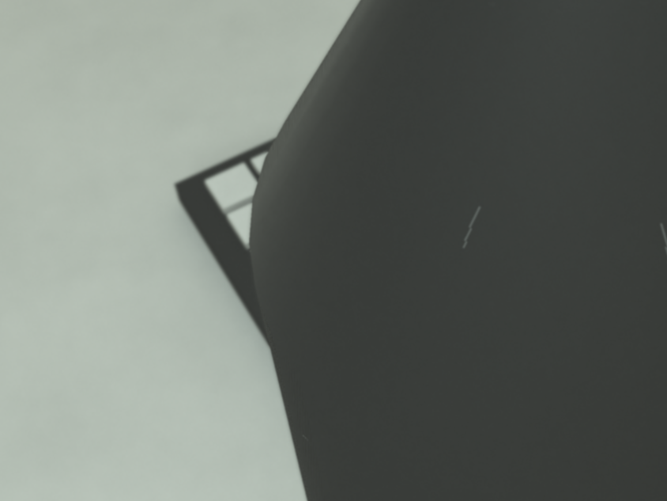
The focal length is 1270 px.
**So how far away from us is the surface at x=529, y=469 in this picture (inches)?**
5.6 inches

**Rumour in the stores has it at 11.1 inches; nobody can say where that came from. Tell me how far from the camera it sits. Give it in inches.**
5.6 inches

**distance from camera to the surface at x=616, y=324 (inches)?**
5.3 inches

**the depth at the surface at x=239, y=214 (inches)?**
18 inches

